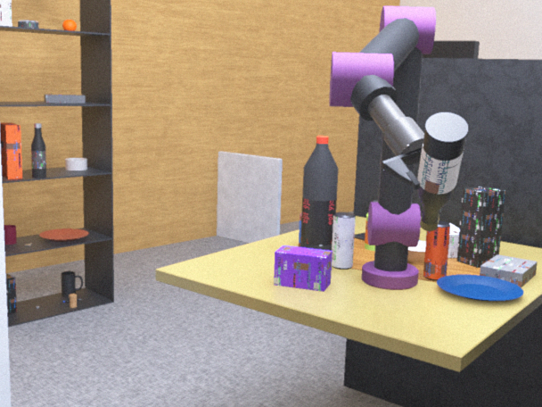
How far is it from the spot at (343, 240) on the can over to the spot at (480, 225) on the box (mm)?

approx. 353 mm

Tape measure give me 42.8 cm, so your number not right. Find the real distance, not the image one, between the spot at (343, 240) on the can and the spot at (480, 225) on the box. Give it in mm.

428 mm

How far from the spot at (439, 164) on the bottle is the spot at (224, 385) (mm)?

approx. 2006 mm

